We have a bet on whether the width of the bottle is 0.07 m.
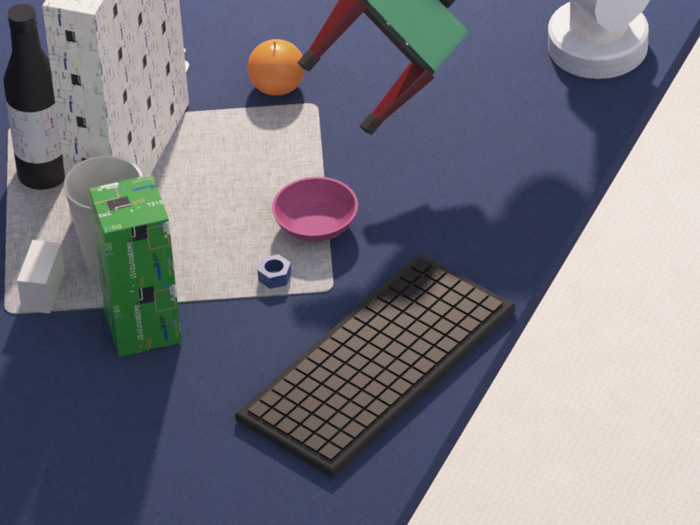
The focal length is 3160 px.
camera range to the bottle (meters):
3.44
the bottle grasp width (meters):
0.05
